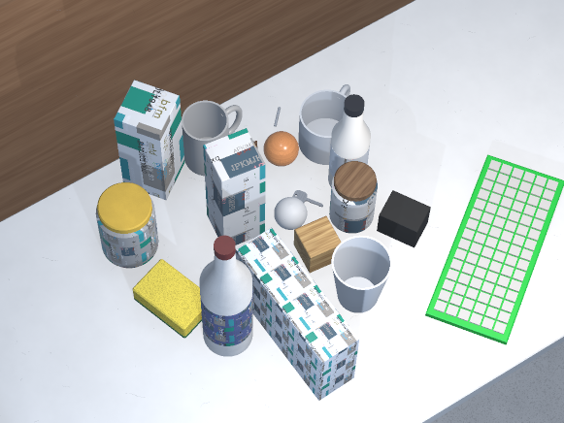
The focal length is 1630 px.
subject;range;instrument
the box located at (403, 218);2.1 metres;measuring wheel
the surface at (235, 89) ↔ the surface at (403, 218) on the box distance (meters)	0.7
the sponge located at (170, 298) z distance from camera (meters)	2.1
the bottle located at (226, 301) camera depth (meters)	1.9
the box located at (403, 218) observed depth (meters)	2.1
